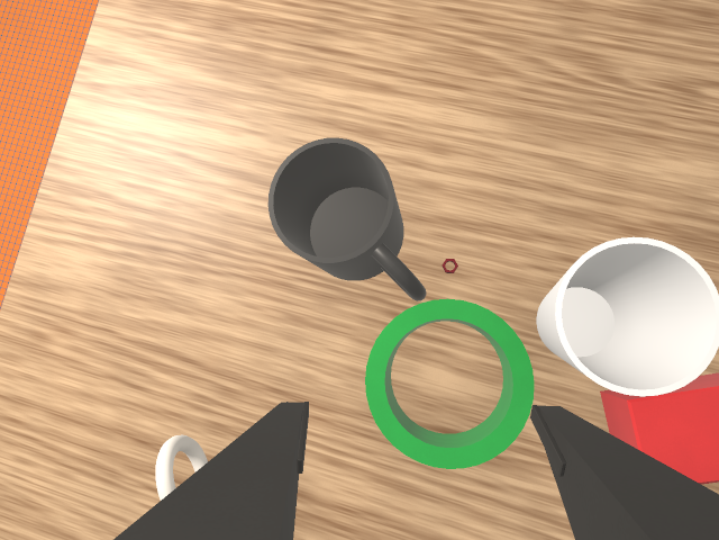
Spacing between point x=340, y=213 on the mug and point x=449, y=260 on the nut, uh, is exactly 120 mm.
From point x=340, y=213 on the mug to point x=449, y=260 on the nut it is 120 mm.
